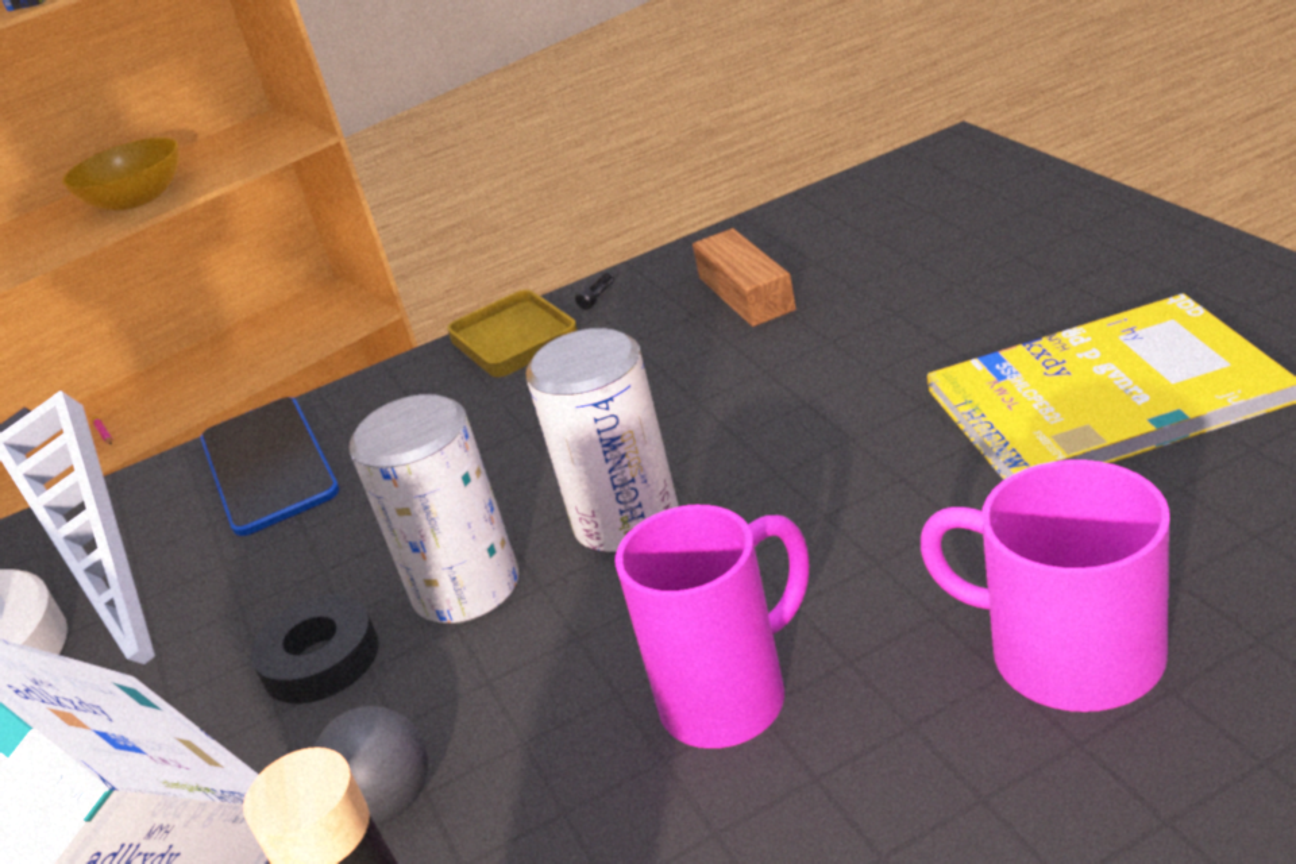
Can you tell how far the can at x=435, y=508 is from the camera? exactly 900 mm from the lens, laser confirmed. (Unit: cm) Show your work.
Distance from the camera = 90.0 cm (given)
So the depth is 90.0 cm.
